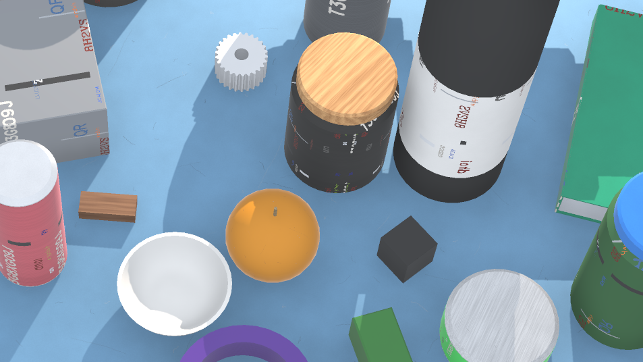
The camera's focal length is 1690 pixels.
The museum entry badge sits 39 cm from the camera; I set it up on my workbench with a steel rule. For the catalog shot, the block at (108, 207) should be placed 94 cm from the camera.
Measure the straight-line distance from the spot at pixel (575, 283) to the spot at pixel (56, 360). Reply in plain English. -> The vector from the spot at pixel (575, 283) to the spot at pixel (56, 360) has a length of 39 cm.
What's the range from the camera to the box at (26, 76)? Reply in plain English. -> The box at (26, 76) has a depth from the camera of 127.2 cm.
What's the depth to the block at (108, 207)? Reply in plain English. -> In camera coordinates, the block at (108, 207) has a depth of 128.7 cm.
